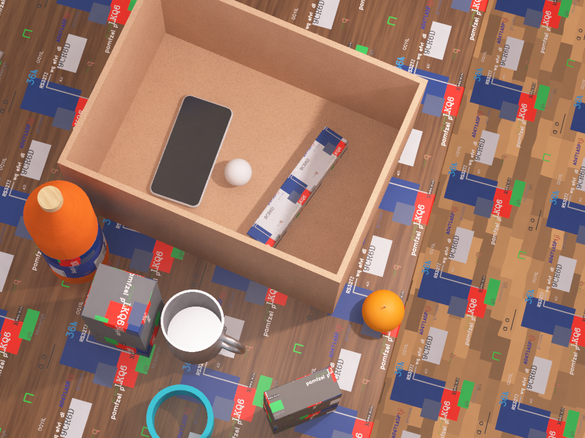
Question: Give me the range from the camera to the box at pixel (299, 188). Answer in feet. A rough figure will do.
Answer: 7 ft

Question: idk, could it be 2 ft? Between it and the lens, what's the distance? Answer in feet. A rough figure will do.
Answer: 7 ft

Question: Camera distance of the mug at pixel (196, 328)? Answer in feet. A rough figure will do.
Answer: 7 ft

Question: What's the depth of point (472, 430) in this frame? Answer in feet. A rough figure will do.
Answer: 9 ft

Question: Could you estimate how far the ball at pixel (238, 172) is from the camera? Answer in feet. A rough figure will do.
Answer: 7 ft

